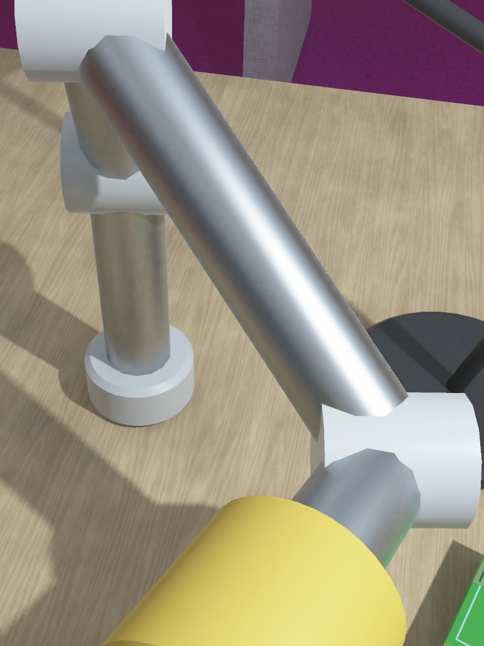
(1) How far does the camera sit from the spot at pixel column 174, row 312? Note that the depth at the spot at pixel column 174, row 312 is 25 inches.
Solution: 25 inches.
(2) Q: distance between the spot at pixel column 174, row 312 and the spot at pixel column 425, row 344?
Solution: 7 inches
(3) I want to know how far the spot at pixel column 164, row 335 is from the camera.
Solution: It's 21.1 inches away.
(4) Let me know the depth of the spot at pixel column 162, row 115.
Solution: 13.3 inches.
